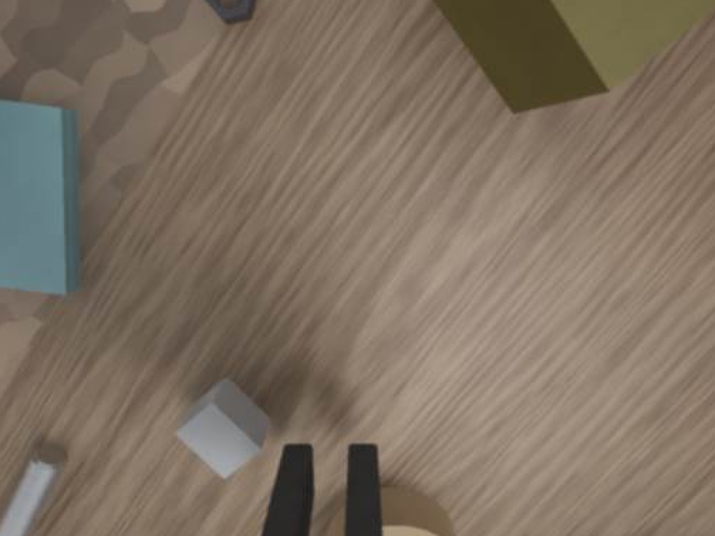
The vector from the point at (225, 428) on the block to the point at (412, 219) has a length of 0.092 meters.
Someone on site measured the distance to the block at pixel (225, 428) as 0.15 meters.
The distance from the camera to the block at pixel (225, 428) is 0.15 meters.
